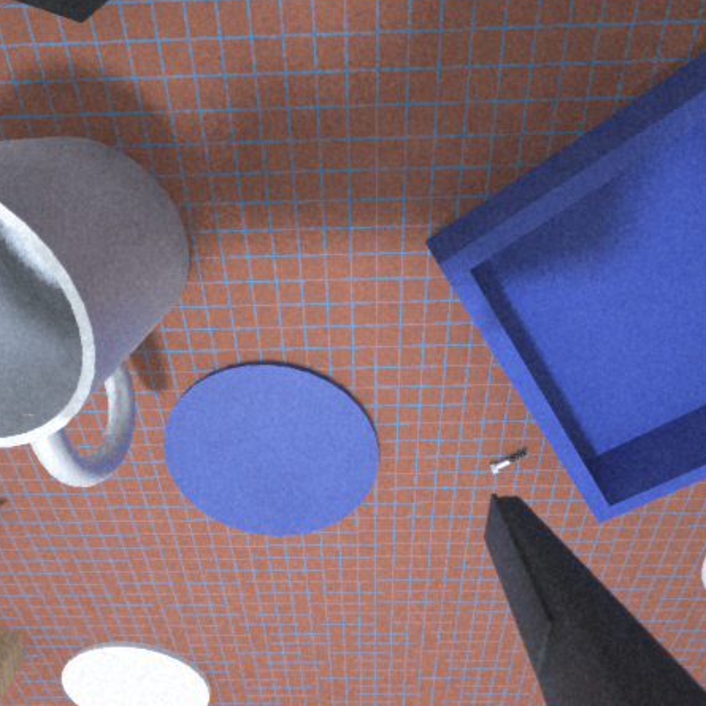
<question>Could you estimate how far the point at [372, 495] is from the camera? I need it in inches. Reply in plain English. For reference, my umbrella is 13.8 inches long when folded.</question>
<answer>Looks like 9.5 inches.</answer>
